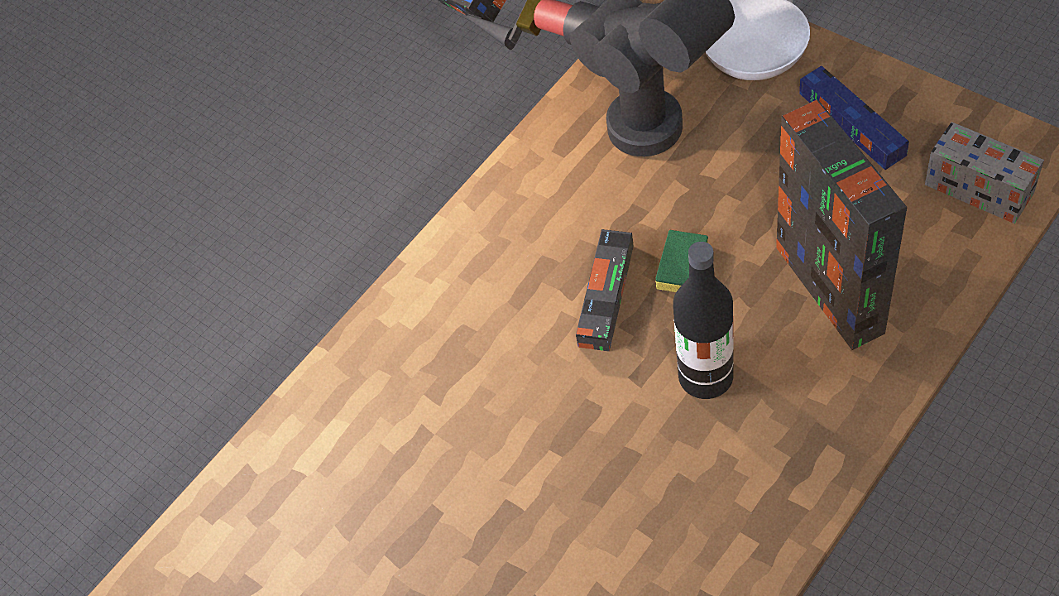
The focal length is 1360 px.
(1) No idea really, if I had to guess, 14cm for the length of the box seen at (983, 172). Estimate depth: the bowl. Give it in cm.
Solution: 220
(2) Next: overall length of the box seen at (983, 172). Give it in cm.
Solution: 15
